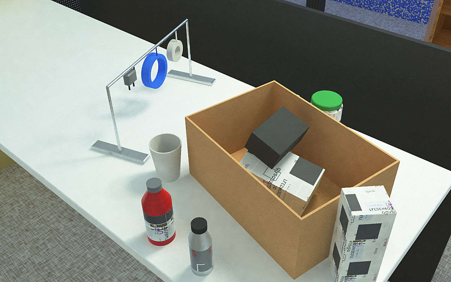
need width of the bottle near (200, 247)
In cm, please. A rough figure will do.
4 centimetres.
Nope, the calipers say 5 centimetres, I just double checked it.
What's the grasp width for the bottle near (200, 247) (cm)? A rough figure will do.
5 centimetres.
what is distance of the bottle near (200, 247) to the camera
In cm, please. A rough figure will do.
101 centimetres.
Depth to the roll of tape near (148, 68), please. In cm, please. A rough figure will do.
147 centimetres.
